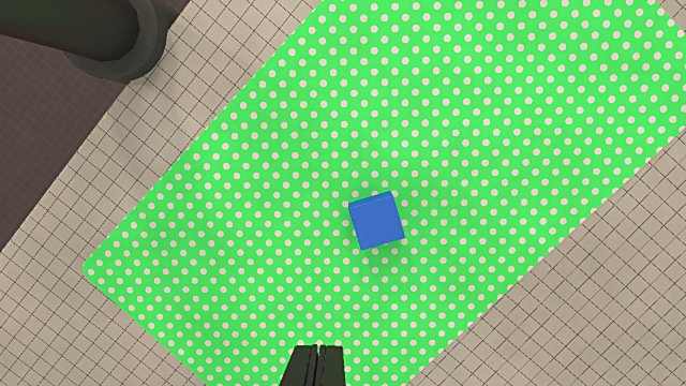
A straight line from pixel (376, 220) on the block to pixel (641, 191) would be 25 cm long.
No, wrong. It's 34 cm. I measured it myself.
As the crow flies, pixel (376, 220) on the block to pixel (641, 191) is 34 cm.
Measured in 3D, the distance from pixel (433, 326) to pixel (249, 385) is 26 cm.
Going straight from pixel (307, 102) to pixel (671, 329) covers 56 cm.
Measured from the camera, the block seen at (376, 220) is 49 cm away.
